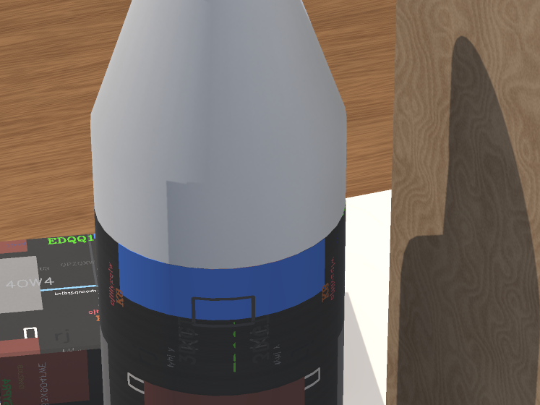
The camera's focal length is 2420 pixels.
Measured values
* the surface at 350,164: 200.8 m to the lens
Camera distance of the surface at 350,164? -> About 200.8 cm, going by the photo. Is 200.8 m a typo?
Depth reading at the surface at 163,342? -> 56.8 cm from the camera.
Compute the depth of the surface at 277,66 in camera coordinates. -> Looks like 54.1 cm.
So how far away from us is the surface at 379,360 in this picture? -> Roughly 72 cm.
